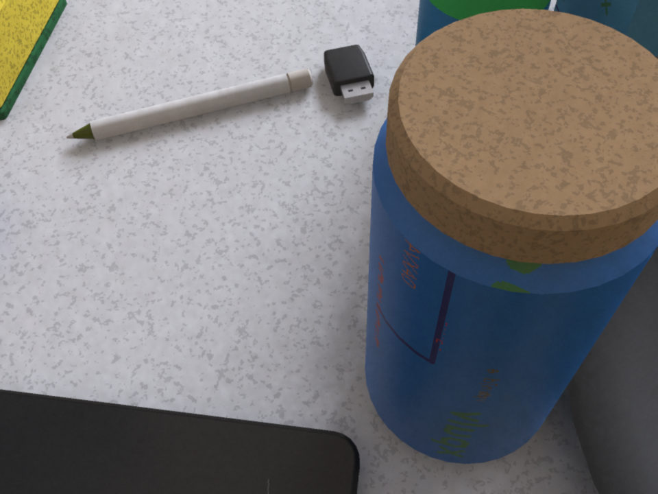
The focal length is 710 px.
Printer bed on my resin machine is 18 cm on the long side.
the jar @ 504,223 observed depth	12.8 cm
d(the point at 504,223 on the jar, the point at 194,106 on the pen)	22.9 cm
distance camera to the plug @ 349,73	33.3 cm
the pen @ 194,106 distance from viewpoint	32.7 cm
